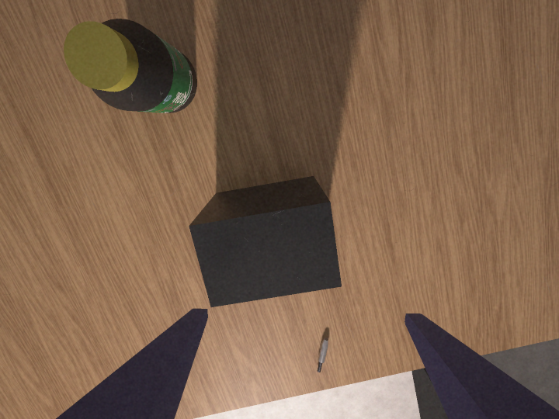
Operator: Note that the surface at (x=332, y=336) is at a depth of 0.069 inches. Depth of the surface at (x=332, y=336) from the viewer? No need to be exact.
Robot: I think there's been a mix-up: it looks like 12 inches, not 0.069 inches.
